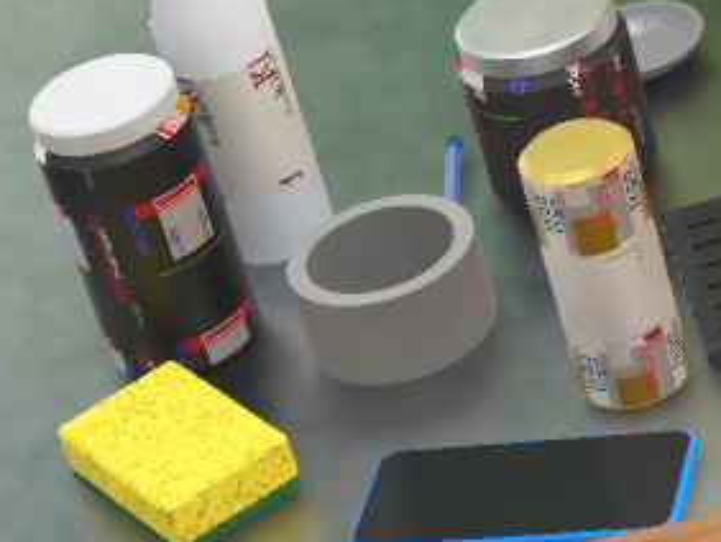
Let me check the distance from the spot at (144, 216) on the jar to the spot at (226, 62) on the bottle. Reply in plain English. About 0.4 ft, straight-line.
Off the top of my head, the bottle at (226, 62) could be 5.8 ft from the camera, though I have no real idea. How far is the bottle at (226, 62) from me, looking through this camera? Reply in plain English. The depth is 5.7 ft.
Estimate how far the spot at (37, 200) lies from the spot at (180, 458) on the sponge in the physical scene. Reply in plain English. Straight line: 1.1 ft.
